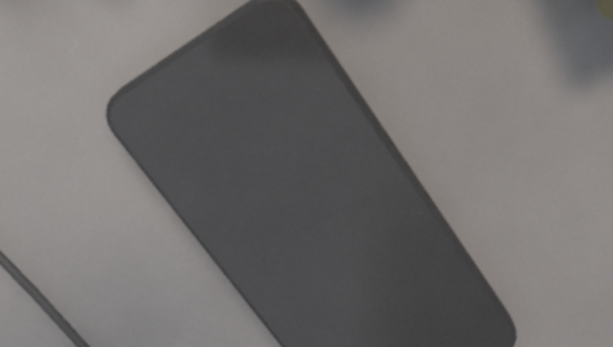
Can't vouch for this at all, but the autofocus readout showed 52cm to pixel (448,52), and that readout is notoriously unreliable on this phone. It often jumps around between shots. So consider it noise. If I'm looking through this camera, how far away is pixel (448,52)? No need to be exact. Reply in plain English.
It's roughly 24cm from the lens.
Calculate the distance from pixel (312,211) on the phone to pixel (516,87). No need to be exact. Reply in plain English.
~8cm
